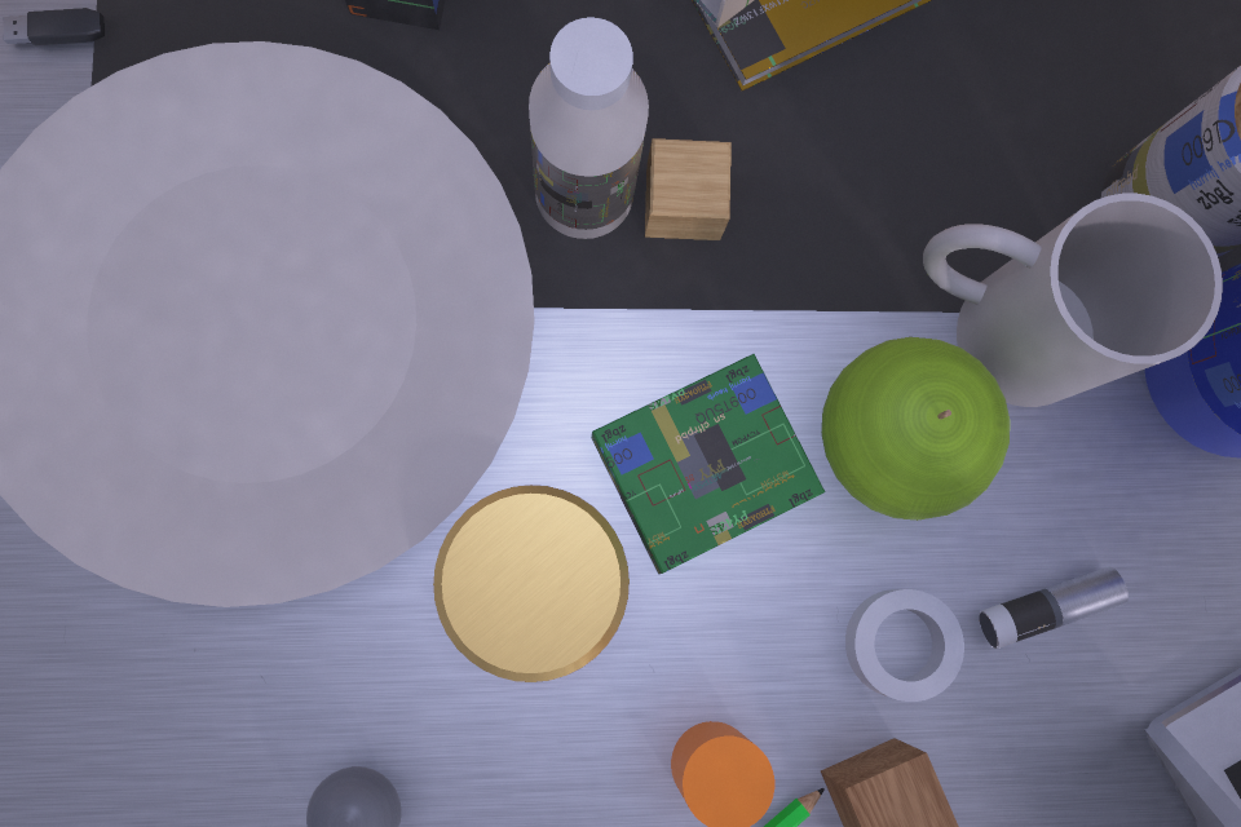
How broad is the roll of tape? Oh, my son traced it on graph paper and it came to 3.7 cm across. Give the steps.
Physical size ≈ 3.7 cm (from the question)
Answer: 3.7 cm
